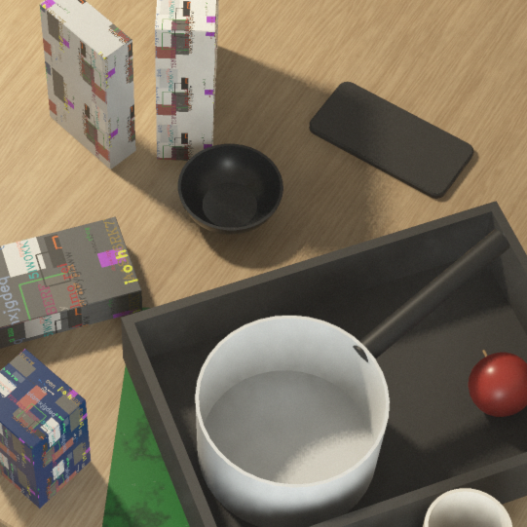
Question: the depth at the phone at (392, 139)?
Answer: 1.88 m from the camera.

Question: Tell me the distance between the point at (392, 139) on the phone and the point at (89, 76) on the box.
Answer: Close to 0.33 m.

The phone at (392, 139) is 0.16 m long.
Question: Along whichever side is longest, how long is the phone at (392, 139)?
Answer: 0.16 m, going by the figure you gave.

